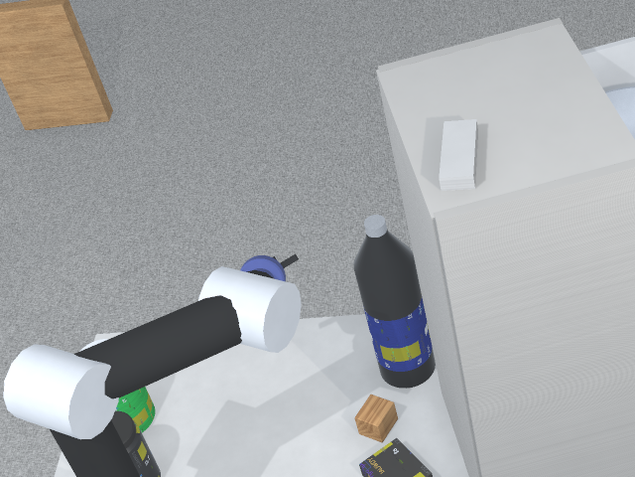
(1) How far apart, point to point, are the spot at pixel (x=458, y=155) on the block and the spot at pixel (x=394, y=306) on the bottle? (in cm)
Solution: 51cm
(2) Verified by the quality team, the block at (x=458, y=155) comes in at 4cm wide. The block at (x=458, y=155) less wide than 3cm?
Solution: no
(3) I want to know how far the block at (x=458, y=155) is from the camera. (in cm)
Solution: 131cm
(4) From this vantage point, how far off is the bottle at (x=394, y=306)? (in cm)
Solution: 181cm
